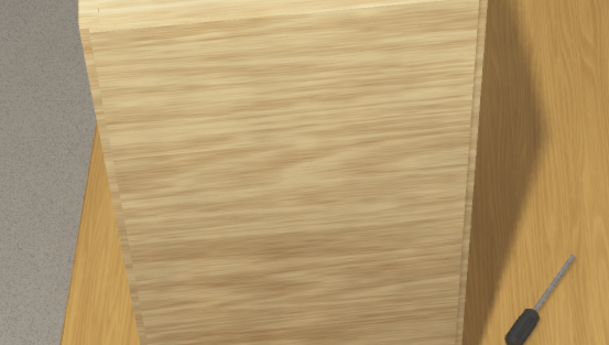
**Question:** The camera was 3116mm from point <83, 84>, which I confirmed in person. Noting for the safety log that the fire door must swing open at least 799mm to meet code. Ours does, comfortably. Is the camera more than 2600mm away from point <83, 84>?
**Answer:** yes

